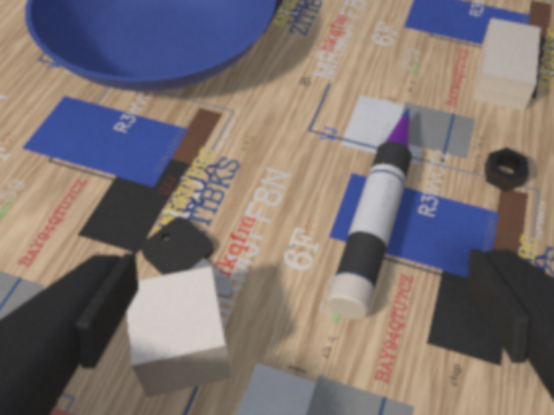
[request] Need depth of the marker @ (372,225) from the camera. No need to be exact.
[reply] 28 cm
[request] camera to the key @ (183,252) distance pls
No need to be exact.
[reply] 29 cm
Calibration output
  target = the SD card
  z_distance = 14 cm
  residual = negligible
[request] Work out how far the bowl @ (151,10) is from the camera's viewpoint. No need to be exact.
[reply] 39 cm
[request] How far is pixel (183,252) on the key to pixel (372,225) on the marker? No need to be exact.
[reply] 9 cm
